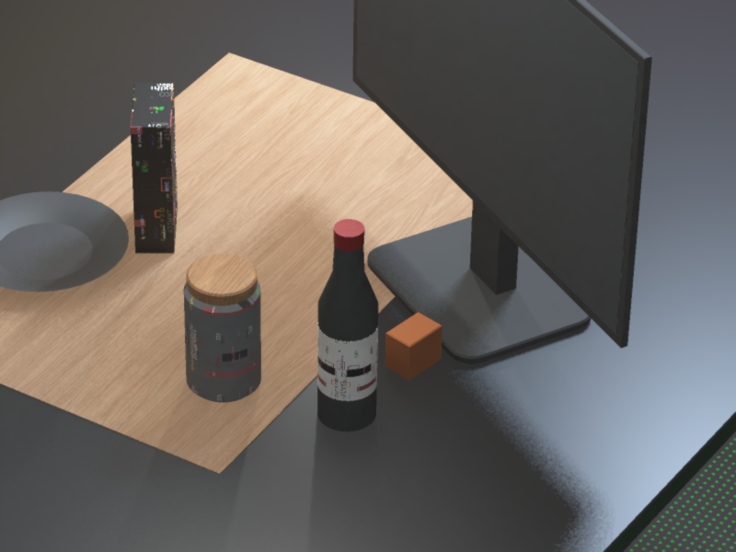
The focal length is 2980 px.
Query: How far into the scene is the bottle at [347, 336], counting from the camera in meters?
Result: 2.93 metres
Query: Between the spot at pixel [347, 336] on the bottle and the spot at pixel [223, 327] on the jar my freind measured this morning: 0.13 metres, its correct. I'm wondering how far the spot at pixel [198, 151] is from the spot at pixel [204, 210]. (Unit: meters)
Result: 0.12 metres
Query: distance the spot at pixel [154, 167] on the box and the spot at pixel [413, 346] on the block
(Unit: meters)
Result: 0.35 metres
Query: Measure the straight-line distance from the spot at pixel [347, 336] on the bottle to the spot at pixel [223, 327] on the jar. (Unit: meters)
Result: 0.13 metres
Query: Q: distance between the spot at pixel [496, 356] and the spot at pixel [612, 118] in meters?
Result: 0.37 metres
